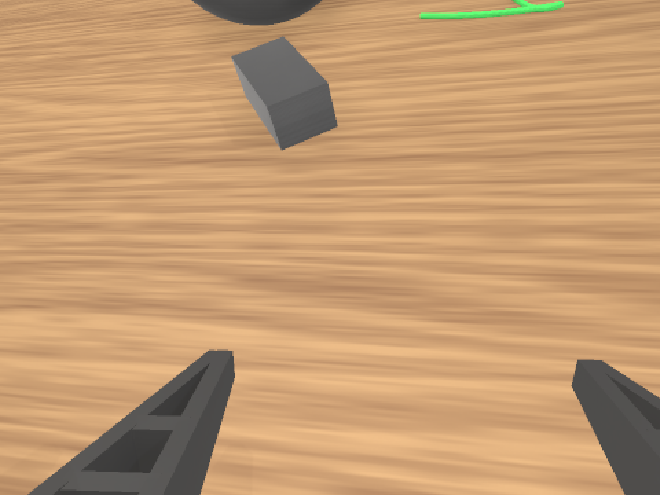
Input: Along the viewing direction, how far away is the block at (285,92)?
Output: ~32.5 cm
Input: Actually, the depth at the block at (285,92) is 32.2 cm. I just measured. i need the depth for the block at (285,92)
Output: 32.2 cm
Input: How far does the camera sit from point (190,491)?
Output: ~7.1 cm
